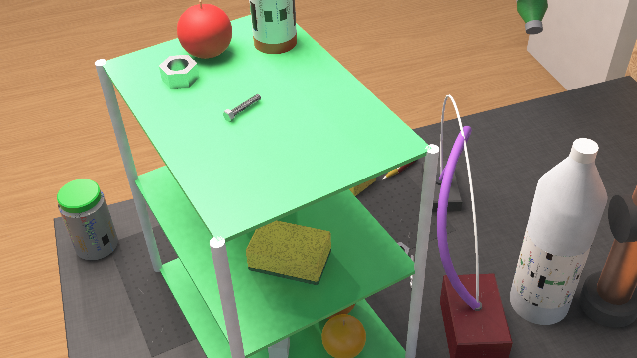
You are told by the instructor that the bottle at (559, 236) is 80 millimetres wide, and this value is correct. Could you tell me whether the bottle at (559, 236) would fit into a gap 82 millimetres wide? Yes
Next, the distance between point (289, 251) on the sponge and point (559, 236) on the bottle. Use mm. 331 millimetres
